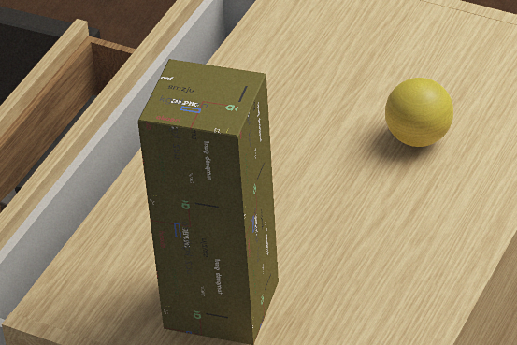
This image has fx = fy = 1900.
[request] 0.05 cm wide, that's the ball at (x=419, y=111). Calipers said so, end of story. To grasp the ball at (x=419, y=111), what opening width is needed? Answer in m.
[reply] It looks closer to 0.05 m, so I'd double-check that 0.05 cm.
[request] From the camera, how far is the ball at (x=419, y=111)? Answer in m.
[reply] 1.54 m
